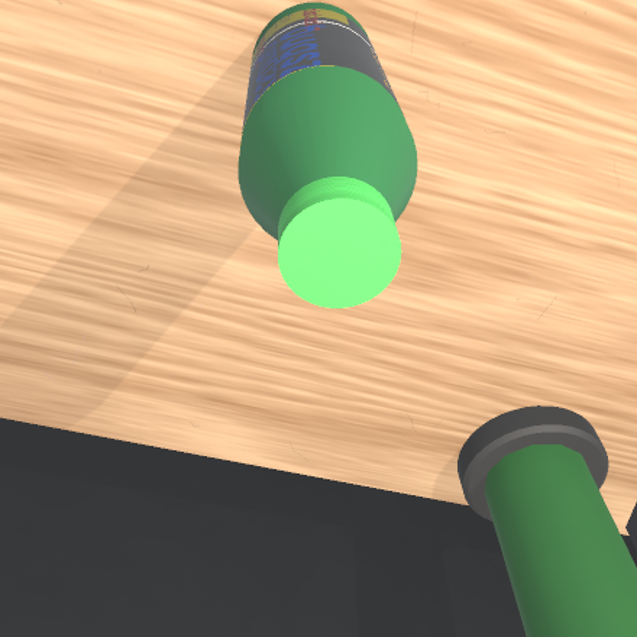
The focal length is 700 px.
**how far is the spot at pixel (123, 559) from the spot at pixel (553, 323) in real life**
332 millimetres

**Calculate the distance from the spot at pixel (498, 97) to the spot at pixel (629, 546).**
511 millimetres

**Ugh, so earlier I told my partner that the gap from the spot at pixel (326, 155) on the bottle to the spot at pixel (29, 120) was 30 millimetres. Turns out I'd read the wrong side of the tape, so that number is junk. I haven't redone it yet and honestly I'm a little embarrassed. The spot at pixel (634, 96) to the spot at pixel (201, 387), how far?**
267 millimetres

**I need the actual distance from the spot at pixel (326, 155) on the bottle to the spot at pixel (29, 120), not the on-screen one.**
196 millimetres

